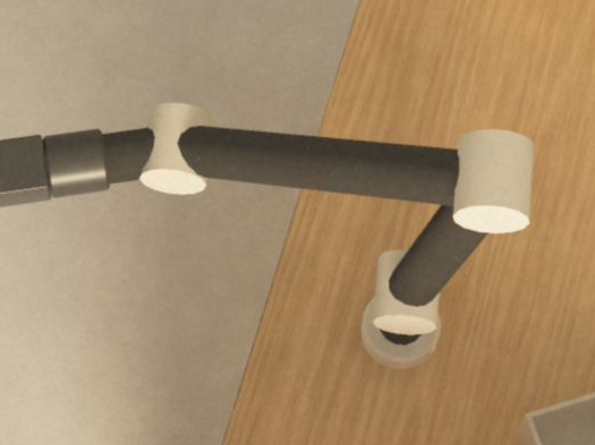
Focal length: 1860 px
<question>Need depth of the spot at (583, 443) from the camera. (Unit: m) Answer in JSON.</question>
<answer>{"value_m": 1.97}</answer>
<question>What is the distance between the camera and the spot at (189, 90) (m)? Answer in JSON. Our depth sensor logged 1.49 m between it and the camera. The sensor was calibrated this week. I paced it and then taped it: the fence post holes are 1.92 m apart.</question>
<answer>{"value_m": 1.49}</answer>
